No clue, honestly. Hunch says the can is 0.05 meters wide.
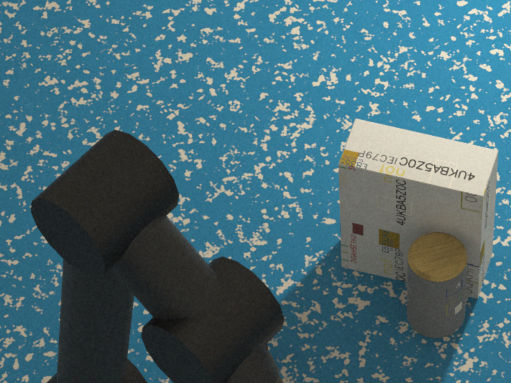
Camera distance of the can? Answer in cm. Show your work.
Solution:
True span ≈ 6.5 cm
Opposite edges: (406, 284), (465, 286)
Span in pixels = √((465 − 406)² + (286 − 284)²) = 59 px
Focal length ≈ 2540 px
Distance from the camera = focal length × true span ÷ span in pixels = 2540 × 6.5 ÷ 59 = 279.8 cm
